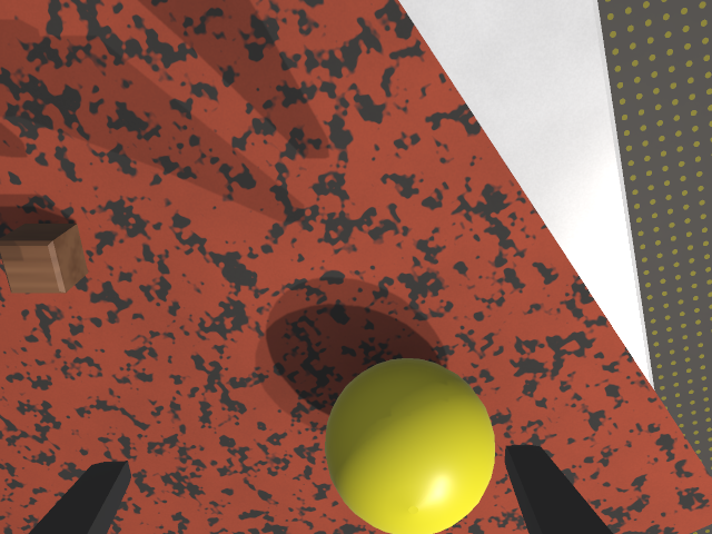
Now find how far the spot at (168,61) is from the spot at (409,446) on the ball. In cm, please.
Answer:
Somewhere around 13.6 cm.
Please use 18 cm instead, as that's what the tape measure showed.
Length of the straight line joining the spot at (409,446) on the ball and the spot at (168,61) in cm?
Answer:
I get 18 cm.
